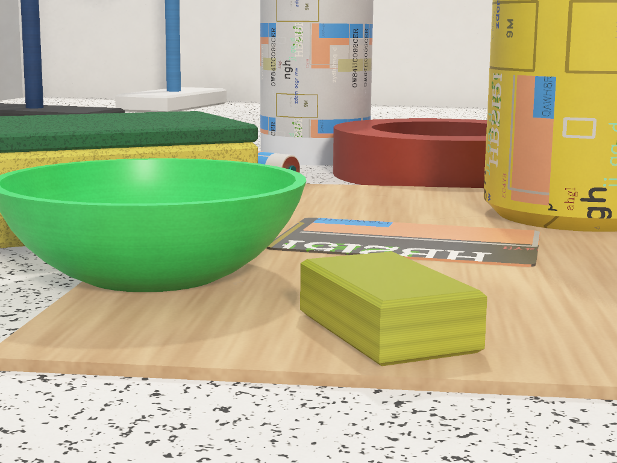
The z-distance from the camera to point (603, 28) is 33.3 cm.
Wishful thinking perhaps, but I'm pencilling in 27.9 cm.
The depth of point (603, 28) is 33.3 cm.
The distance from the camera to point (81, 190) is 30.8 cm.
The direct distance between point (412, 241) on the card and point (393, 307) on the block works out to 12.5 cm.
